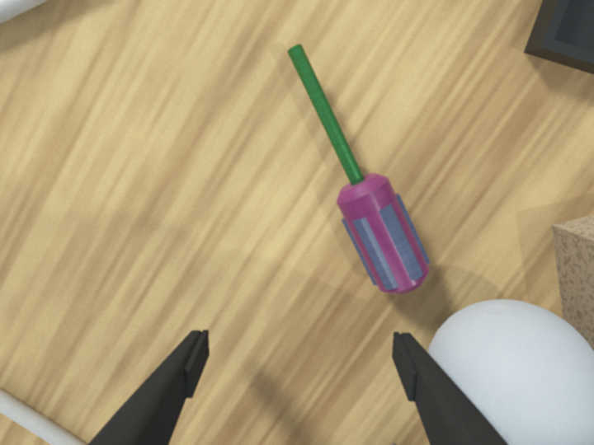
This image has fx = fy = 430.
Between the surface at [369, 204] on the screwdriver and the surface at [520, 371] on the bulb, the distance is 67 millimetres.
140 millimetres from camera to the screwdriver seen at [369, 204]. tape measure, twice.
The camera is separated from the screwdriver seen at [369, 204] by 140 millimetres.
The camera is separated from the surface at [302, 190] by 159 millimetres.
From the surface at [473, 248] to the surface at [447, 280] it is 16 millimetres.
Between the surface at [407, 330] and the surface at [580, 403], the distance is 64 millimetres.
